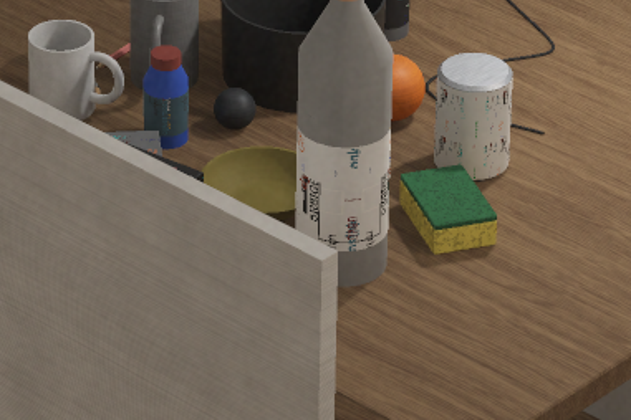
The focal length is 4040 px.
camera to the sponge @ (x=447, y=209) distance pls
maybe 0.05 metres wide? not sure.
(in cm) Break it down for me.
Actual span ≈ 7.7 cm
Edge pixels: (408, 215), (487, 202)
Span in pixels = √((487 - 408)² + (215 - 202)²) = 80 px
Distance from the camera = focal length · actual span / span in pixels = 4040 · 7.7 / 80 = 388.9 cm
